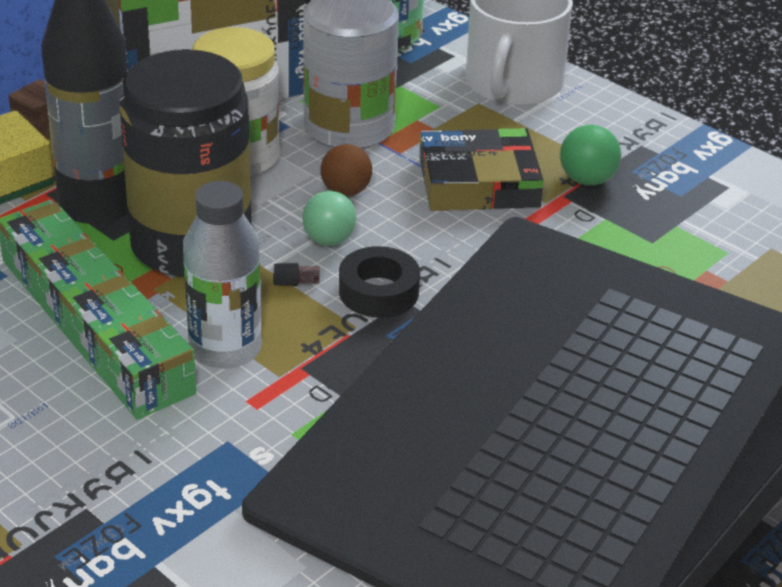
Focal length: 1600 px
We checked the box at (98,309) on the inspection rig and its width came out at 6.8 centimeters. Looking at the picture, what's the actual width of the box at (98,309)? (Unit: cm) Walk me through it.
Actual span = 6.8 cm, as given
There's nothing to calculate: the width is 6.8 cm.
